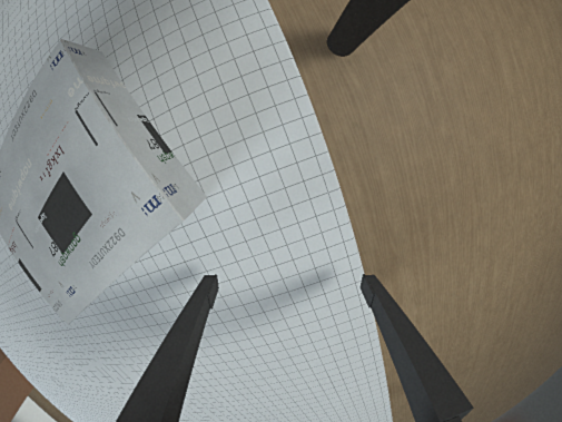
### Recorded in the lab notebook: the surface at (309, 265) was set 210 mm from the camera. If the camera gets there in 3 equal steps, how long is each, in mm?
70 mm

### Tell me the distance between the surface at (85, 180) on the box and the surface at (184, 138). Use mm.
79 mm

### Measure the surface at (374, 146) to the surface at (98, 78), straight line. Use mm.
811 mm

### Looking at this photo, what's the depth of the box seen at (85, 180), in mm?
130 mm

